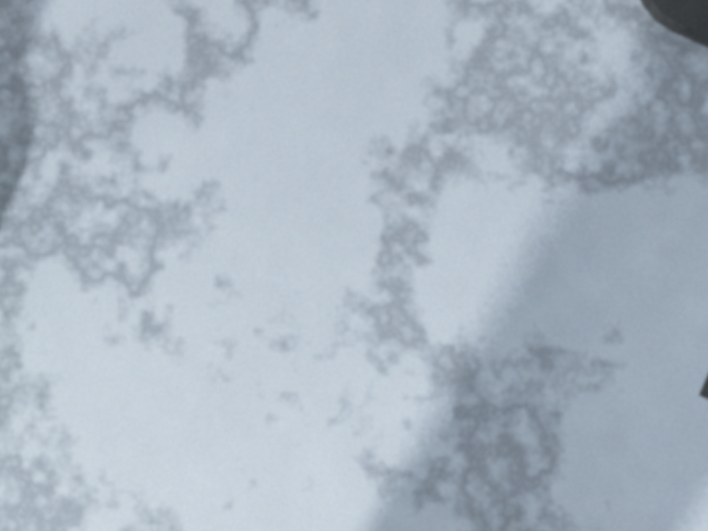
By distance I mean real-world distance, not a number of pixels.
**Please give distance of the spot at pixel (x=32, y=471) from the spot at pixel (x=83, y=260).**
8 cm

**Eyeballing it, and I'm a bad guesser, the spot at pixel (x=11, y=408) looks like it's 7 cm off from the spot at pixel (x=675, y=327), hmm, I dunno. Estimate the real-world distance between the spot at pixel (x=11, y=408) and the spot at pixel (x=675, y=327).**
26 cm

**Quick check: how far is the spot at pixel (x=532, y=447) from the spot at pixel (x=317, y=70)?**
17 cm

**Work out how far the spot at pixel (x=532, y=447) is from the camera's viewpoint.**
128 cm

